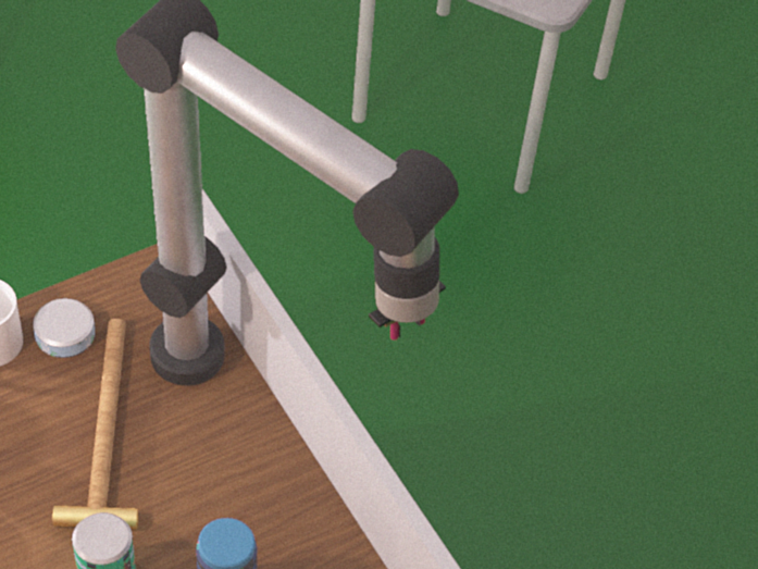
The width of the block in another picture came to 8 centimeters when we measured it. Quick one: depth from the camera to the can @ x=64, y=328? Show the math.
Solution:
True size ≈ 8.5 cm
Edge pixels: (34, 328), (94, 328)
Size in pixels = 94 - 34 = 60 px
Focal length ≈ 1670 px
Depth = focal length * true size / size in pixels = 1670 * 8.5 / 60 = 236.6 cm
